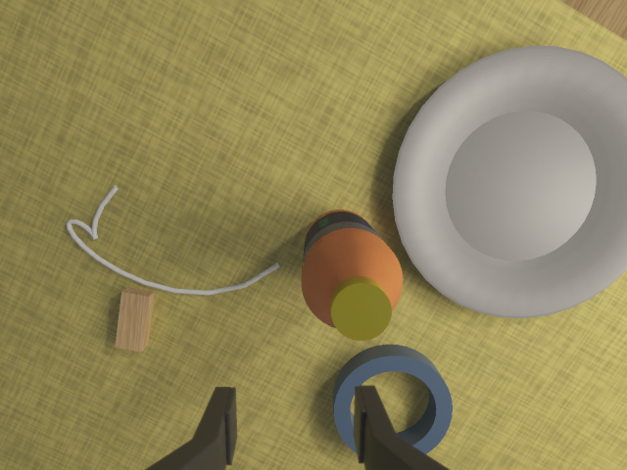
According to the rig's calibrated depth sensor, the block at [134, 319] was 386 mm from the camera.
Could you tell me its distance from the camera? 386 mm
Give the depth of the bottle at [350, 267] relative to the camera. about 241 mm
